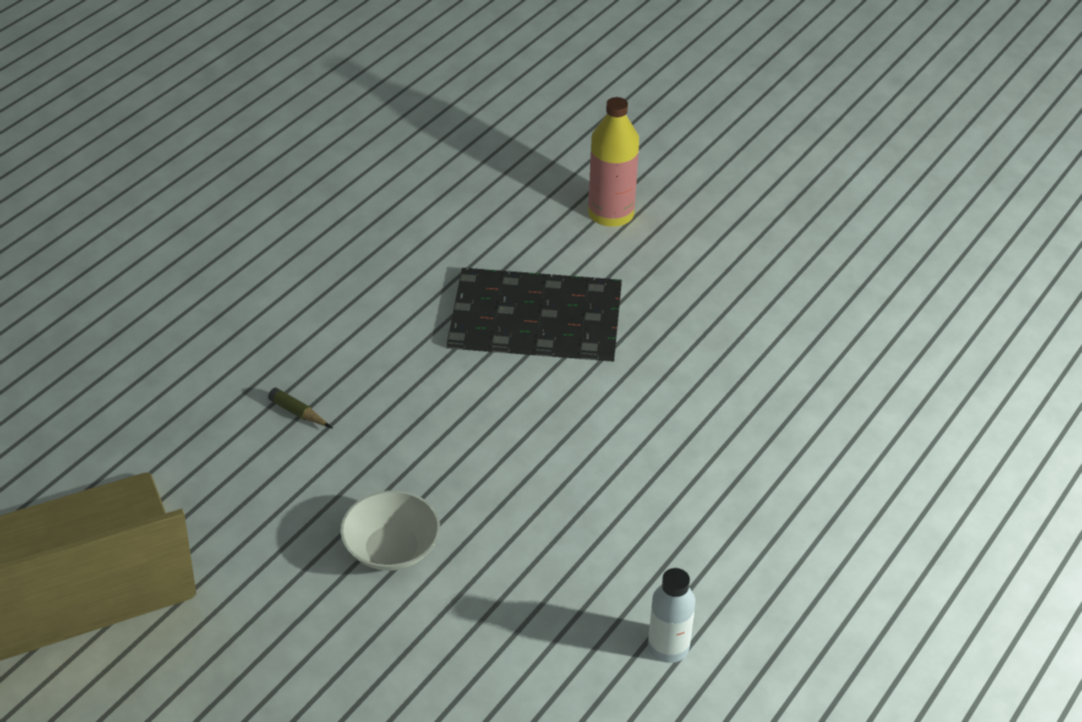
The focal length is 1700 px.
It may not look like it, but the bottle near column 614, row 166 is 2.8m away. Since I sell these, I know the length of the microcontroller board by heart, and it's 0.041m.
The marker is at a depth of 2.5m.
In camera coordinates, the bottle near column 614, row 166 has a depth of 2.8m.
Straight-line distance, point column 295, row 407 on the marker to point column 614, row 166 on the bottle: 0.7m.
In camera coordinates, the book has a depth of 2.7m.
